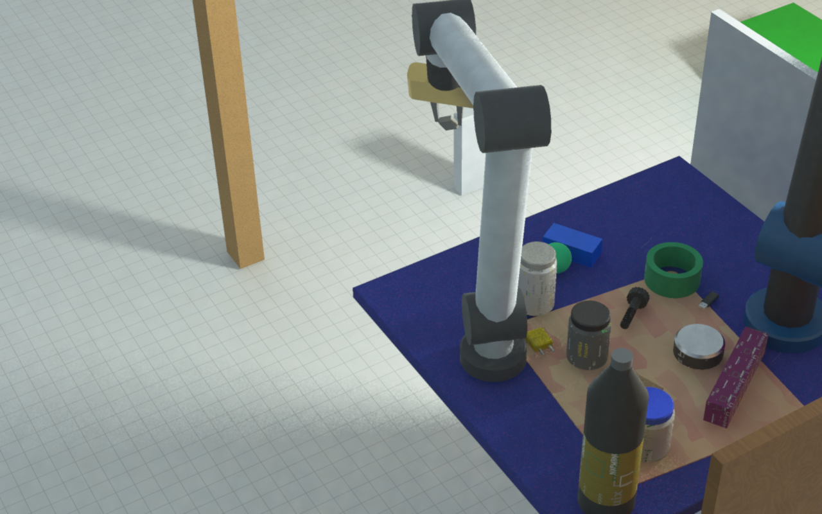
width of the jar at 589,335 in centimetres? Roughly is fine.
About 7 centimeters
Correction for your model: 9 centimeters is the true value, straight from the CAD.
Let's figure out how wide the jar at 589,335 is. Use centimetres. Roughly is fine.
9 centimeters
